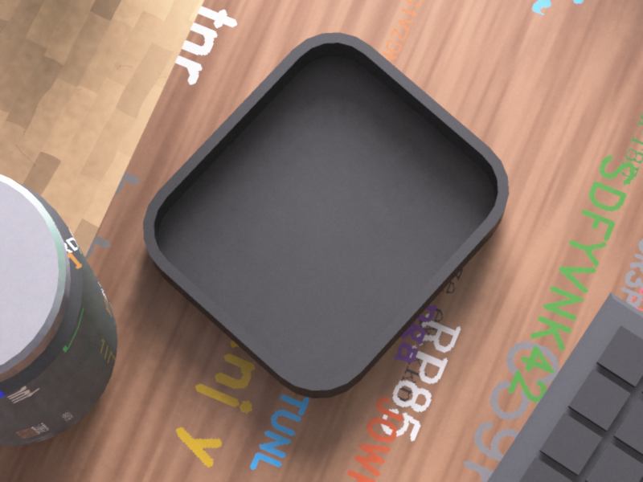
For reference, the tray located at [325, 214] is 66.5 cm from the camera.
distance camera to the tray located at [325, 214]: 66.5 cm
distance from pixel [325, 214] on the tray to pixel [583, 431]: 11 cm
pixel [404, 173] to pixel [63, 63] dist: 12.1 cm
